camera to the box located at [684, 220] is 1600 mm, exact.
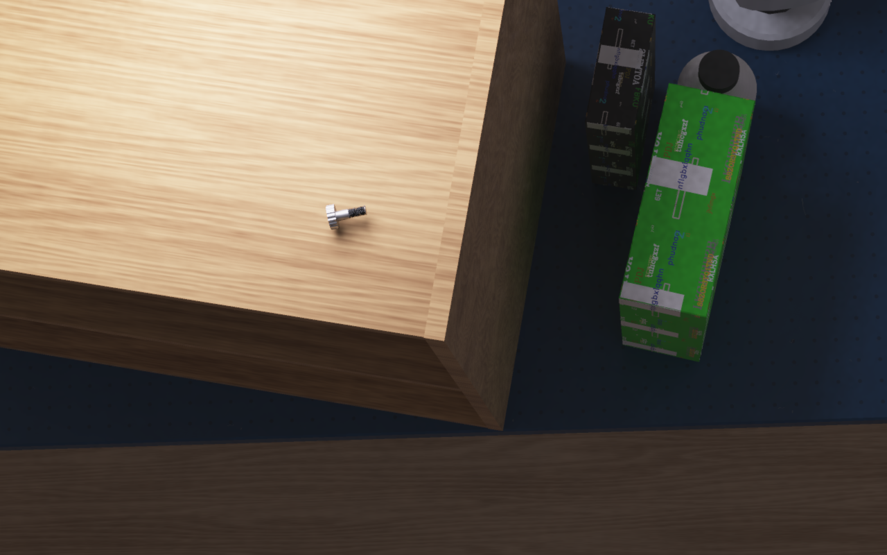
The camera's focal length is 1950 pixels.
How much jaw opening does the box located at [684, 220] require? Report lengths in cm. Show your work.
Depth ~ 160.0 cm, as given
Edges: (639, 211), (727, 231)
Size in the image = sqrt((727 - 639)**2 + (231 - 211)**2) = 90 px
Actual size = depth * size in the image / focal length = 160.0 * 90 / 1950 = 7.4 cm
